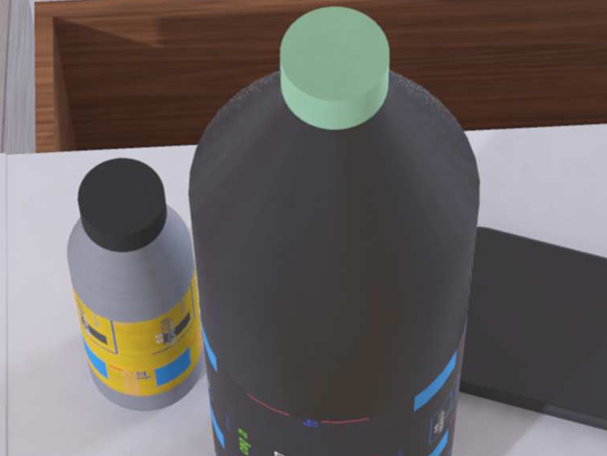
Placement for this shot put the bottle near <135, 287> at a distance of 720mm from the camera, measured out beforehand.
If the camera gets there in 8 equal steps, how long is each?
90mm
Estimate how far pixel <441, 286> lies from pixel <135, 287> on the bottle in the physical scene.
134mm
